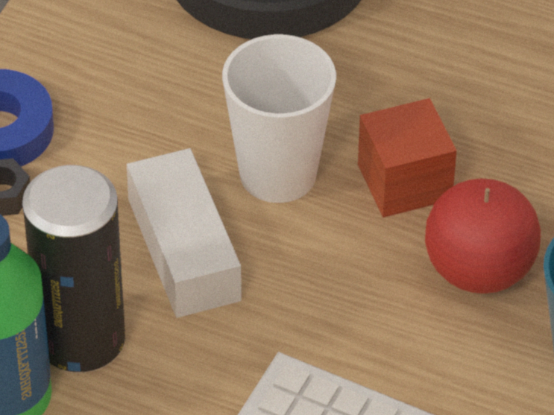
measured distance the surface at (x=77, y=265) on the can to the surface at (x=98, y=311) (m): 0.05
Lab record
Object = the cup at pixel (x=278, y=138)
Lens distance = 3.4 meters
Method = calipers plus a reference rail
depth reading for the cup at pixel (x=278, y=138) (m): 3.4
